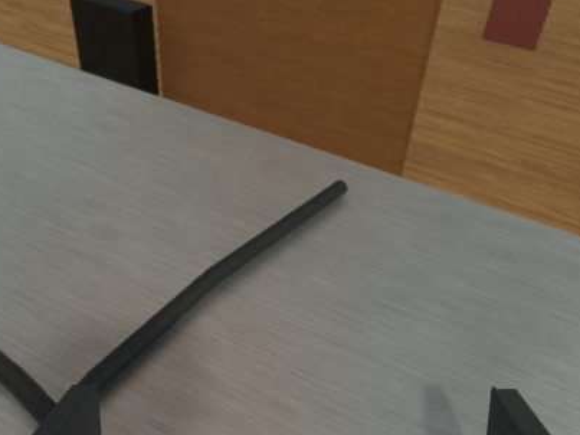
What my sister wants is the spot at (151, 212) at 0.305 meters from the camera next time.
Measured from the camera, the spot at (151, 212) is 0.231 meters away.
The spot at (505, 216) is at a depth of 0.247 meters.
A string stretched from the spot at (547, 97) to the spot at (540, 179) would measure 0.623 meters.
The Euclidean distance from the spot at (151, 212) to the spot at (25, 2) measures 2.666 meters.
